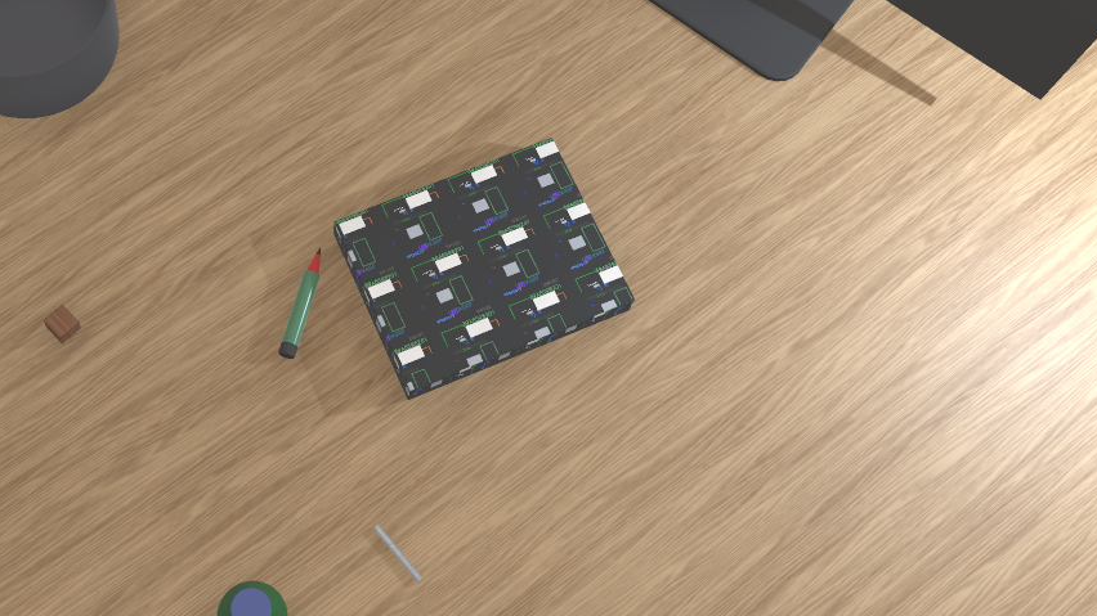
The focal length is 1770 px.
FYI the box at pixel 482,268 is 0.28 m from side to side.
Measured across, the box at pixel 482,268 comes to 0.28 m.
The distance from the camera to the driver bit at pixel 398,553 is 1.89 m.
